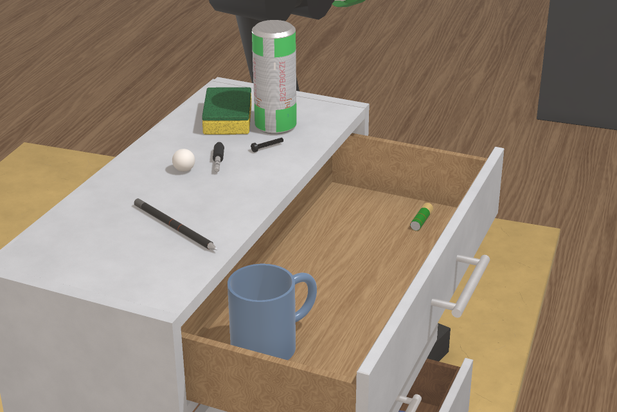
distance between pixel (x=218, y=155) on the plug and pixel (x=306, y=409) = 38 cm.
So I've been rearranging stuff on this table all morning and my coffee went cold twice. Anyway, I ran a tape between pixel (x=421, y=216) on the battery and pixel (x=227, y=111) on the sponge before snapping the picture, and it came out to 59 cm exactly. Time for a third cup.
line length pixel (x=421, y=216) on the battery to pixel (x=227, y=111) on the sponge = 59 cm.
